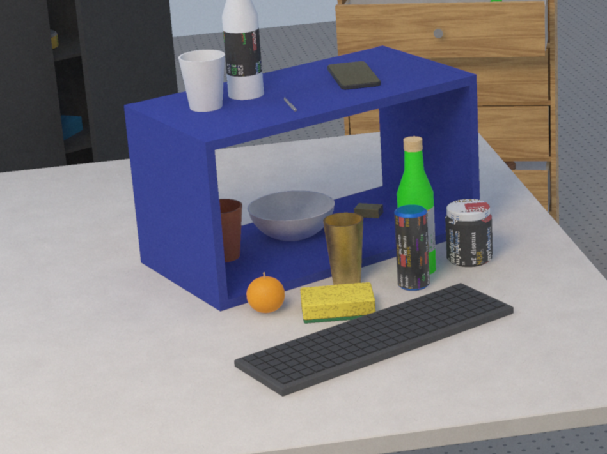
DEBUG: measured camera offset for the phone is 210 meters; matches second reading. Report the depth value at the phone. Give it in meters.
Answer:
Roughly 2.81 meters. The 210 meters figure must have the wrong number or unit.
